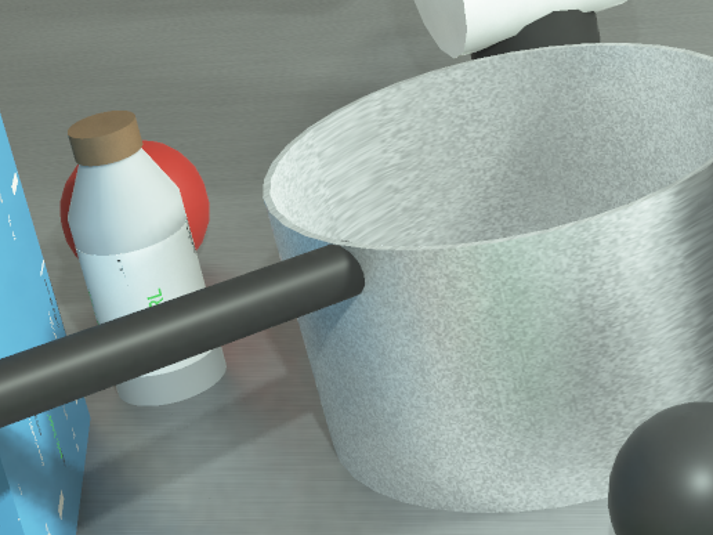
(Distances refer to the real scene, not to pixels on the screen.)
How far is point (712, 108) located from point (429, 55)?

43 cm

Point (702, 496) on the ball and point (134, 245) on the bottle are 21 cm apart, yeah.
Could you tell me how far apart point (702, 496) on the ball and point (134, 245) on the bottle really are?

21 cm

